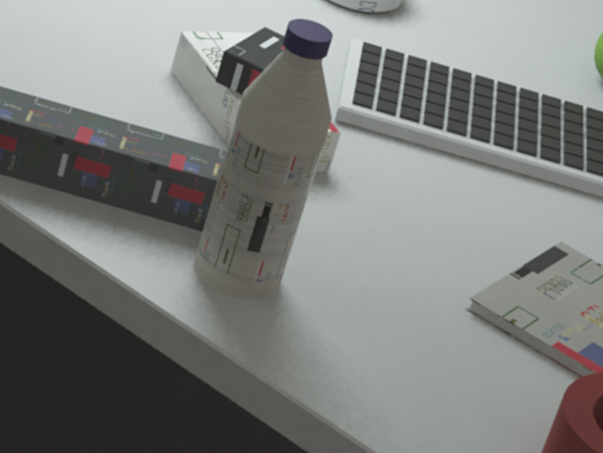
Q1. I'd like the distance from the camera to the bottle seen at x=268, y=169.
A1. roughly 1.6 metres

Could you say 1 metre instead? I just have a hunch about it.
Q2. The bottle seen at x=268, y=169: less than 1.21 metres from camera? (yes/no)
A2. no

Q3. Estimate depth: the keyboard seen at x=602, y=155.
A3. roughly 1.94 metres

